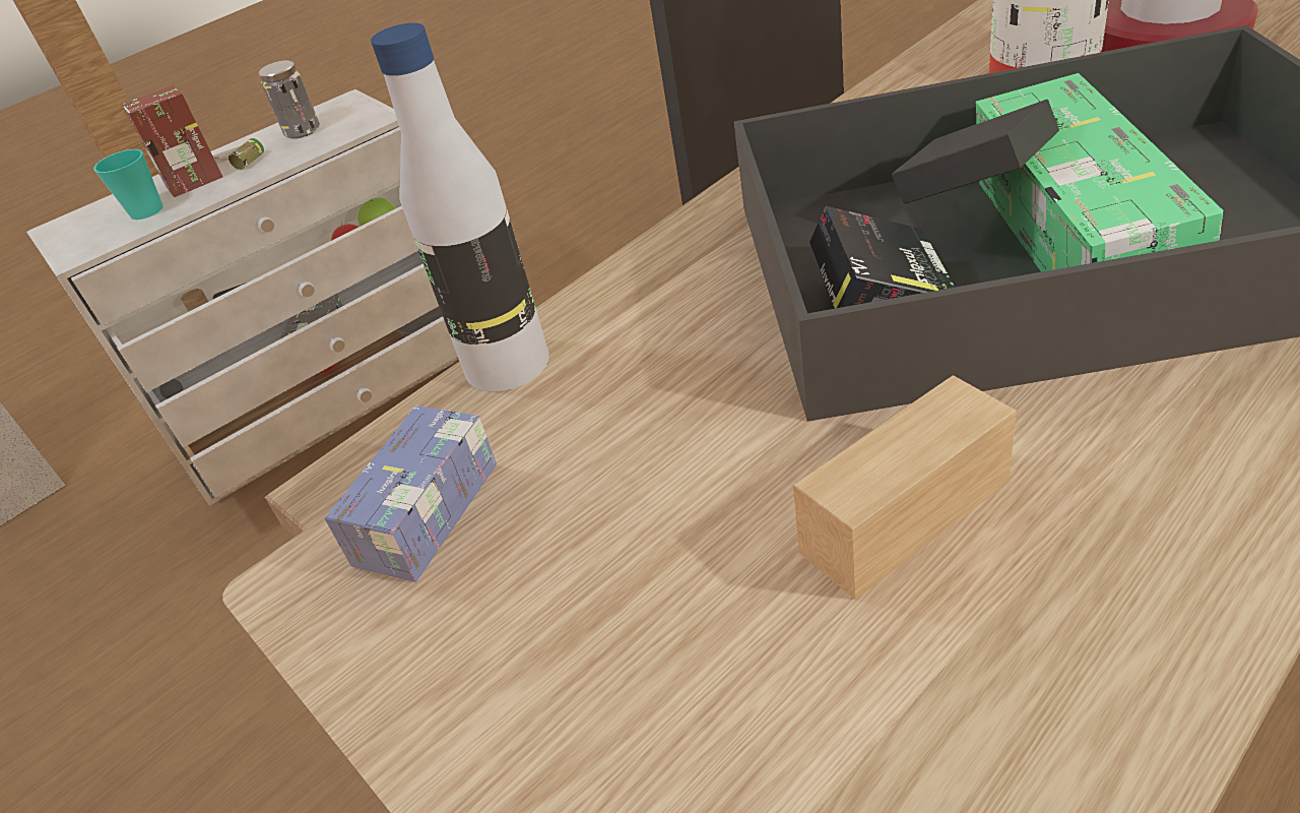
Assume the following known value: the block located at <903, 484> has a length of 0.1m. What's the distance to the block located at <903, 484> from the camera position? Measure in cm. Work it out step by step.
Real size ≈ 10.0 cm (given)
Edge pixels: (804, 557), (1004, 404)
Apparent size = sqrt((1004 - 804)^2 + (557 - 404)^2) = 252 px
Focal length ≈ 980 px
Distance = focal length * real size / apparent size = 980 * 10.0 / 252 = 38.9 cm
